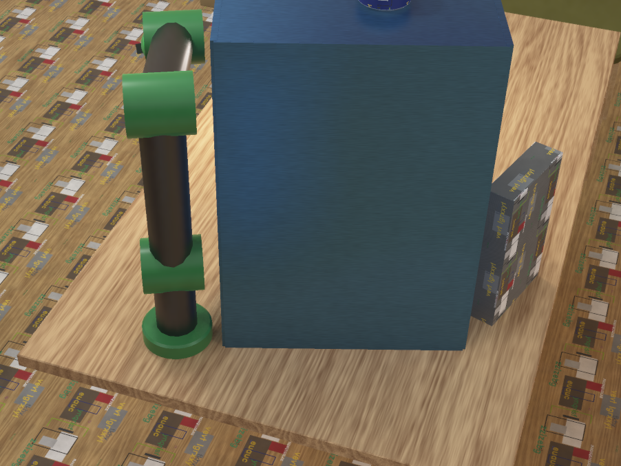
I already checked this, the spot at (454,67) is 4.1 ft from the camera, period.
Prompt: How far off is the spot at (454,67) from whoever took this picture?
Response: It's 4.1 ft.

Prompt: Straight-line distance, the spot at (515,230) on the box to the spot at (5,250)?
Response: It comes to 4.4 ft.

